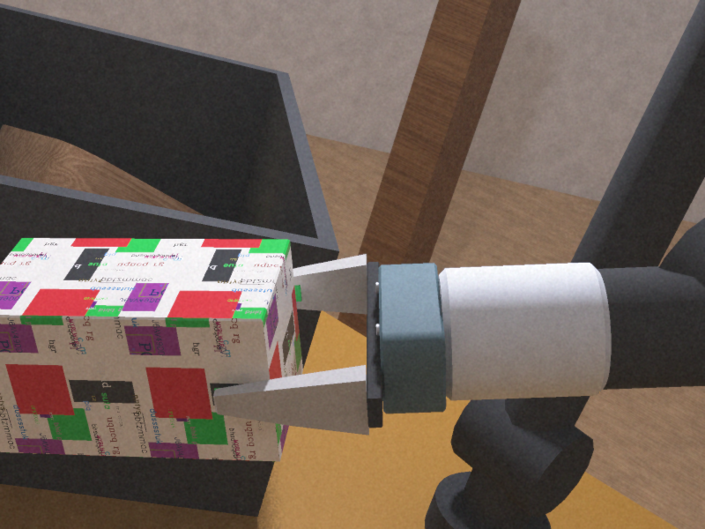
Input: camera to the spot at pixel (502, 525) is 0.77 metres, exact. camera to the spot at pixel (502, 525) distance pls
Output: From what you told me, 0.77 metres.
